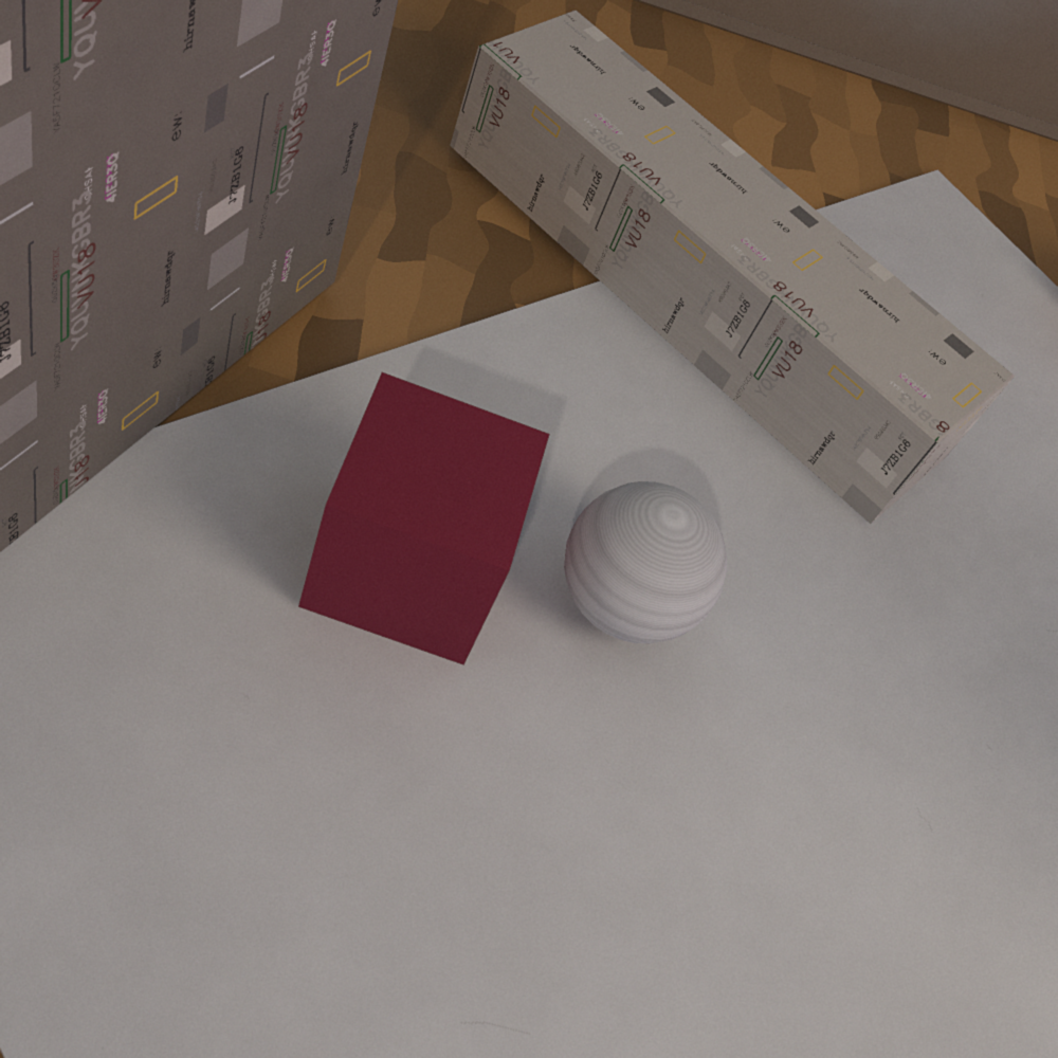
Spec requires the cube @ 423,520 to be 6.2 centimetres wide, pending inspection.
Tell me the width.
4.5 centimetres.
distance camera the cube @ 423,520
31.1 centimetres.
